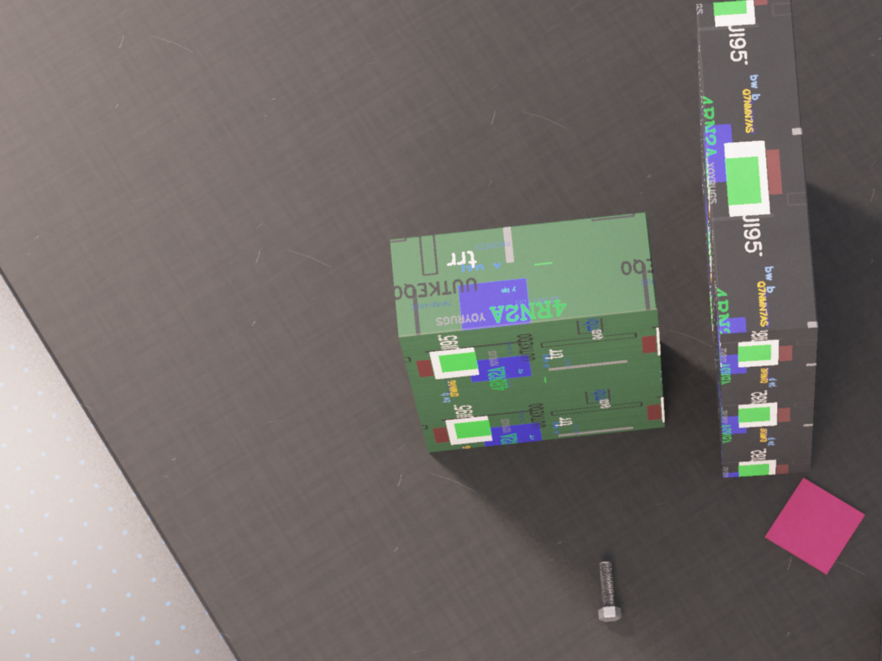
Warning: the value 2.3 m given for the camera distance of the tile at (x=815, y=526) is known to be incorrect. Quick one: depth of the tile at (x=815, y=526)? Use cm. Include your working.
Real span ≈ 4.6 cm
Endpoints: (784, 507), (845, 545)
Apparent span = √((845 - 784)² + (545 - 507)²) = 72 px
Focal length ≈ 4070 px
Depth = focal length · real span / apparent span = 4070 · 4.6 / 72 = 260.0 cm
